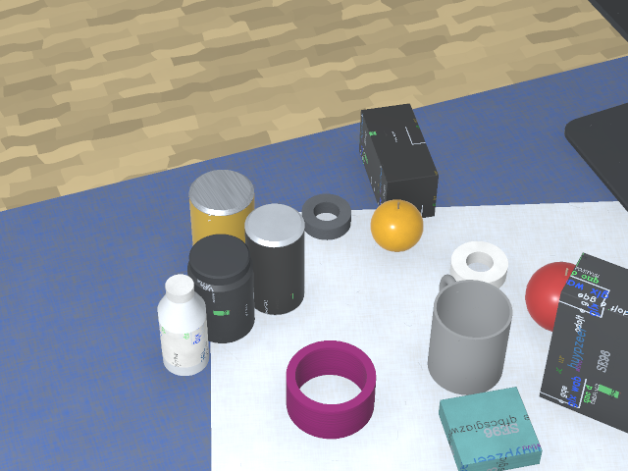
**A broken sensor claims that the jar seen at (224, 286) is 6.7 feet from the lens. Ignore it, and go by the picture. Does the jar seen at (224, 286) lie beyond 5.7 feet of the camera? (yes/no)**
No

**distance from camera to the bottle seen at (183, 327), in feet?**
About 4.8 feet

